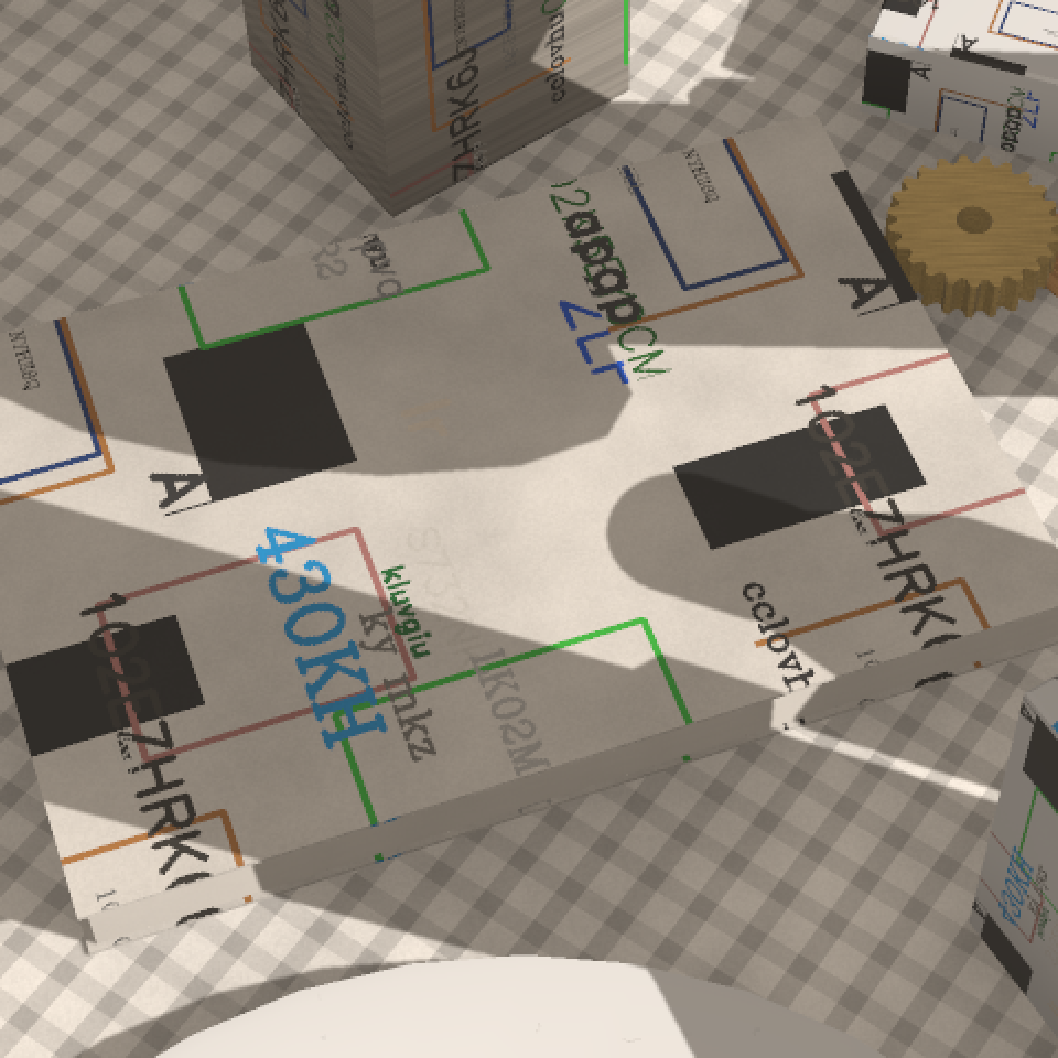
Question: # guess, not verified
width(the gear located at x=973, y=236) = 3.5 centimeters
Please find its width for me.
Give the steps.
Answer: Depth ≈ 66.0 cm
Edge pixels: (887, 226), (1056, 245)
Size in pixels = sqrt((1056 - 887)^2 + (245 - 226)^2) = 170 px
Focal length ≈ 2750 px
Real size = depth * size in pixels / focal length = 66.0 * 170 / 2750 = 4.1 cm
